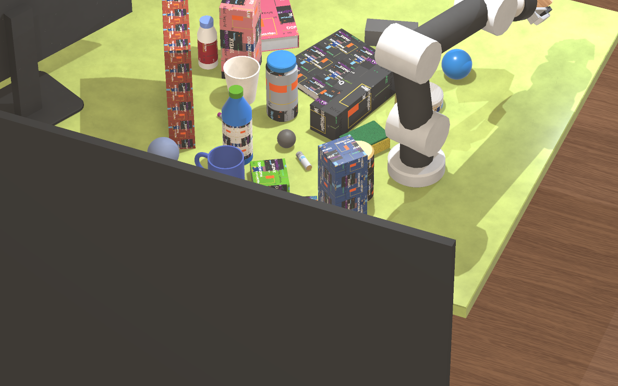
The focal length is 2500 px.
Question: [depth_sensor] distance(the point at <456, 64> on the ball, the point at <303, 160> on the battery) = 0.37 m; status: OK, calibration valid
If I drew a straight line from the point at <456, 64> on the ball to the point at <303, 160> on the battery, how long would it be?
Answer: I get 0.37 m.

